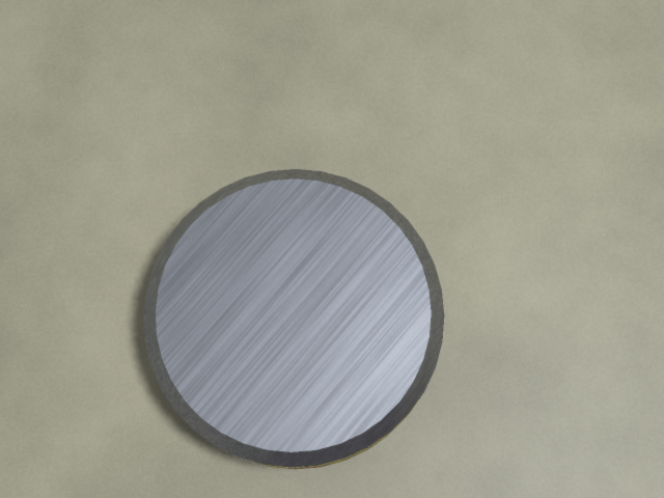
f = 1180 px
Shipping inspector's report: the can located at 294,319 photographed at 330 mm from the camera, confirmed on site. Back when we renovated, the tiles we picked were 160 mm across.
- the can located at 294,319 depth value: 330 mm
